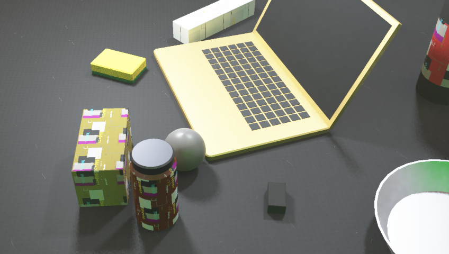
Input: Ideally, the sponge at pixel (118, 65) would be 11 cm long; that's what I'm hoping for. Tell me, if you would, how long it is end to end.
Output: About 9.7 cm.
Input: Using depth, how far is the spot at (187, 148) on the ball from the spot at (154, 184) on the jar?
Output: About 12.4 cm.
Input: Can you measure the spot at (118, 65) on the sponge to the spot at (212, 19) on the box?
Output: About 23.8 cm.
